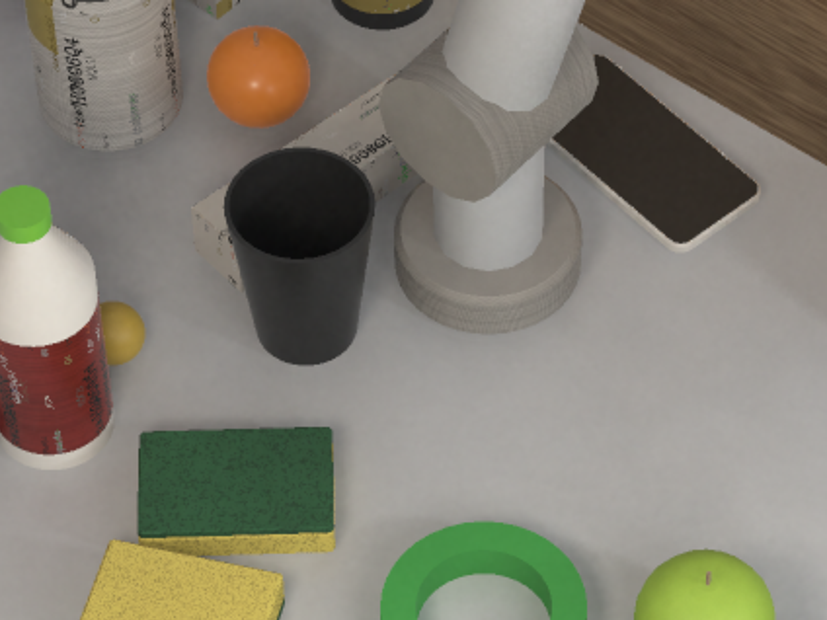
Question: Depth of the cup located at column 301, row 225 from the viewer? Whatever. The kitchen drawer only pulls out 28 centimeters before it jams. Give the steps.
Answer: Physical span: about 12.7 cm
Edge pixels: (299, 149), (299, 363)
Apparent span = 363 - 149 = 214 px
Focal length: about 3620 px
Distance = focal length * physical span / apparent span = 3620 * 12.7 / 214 = 214.8 cm
